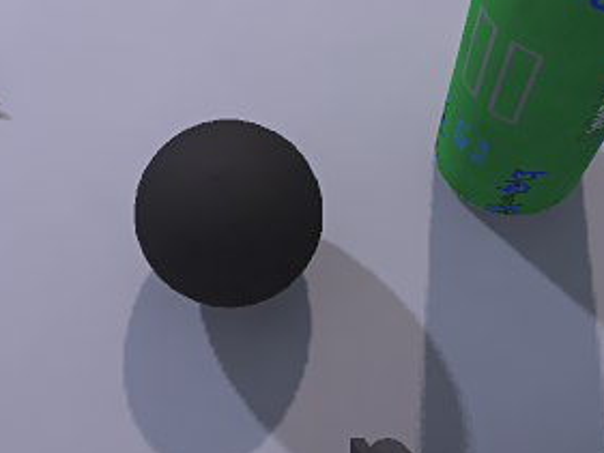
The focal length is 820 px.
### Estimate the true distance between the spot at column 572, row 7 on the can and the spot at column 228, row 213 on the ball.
About 110 millimetres.

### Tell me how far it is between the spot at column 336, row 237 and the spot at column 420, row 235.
About 31 millimetres.

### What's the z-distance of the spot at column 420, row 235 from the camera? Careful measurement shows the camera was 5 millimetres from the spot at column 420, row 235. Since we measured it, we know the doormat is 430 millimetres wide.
Roughly 323 millimetres. The 5 millimetres figure must have the wrong number or unit.

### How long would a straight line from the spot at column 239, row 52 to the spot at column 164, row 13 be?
About 43 millimetres.

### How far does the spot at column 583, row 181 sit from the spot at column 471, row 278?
About 58 millimetres.

